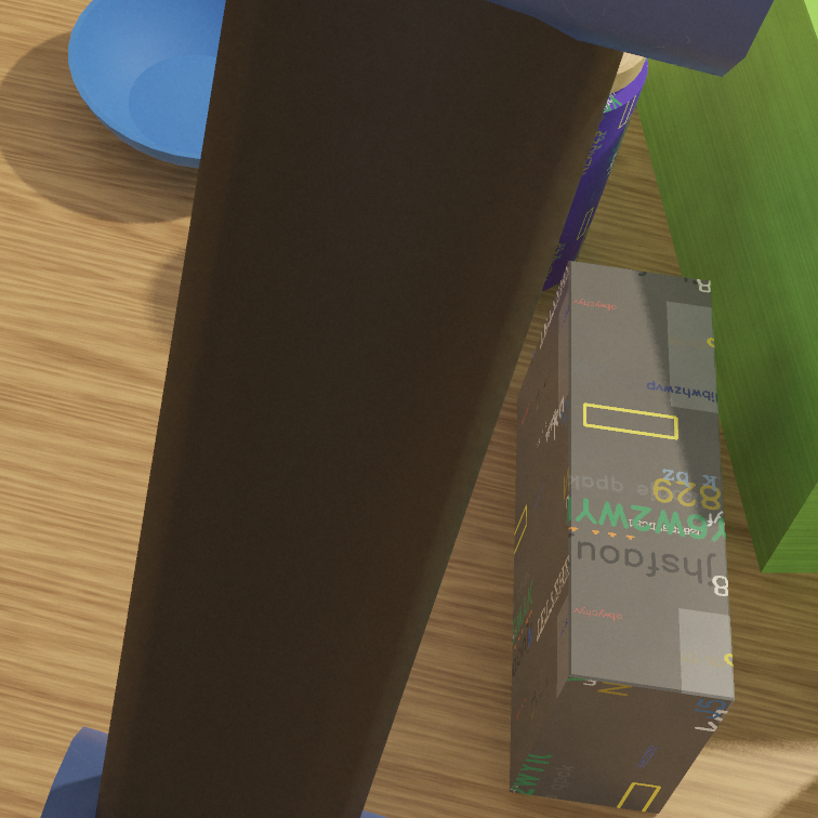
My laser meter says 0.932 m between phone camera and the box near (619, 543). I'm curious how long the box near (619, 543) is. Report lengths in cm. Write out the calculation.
Depth = 93.2 cm (given)
Edge pixels: (620, 808), (631, 270)
Span in pixels = √((631 − 620)² + (808 − 270)²) = 538 px
Focal length ≈ 1920 px
True span = depth × span in pixels ÷ focal length = 93.2 × 538 ÷ 1920 = 26.1 cm
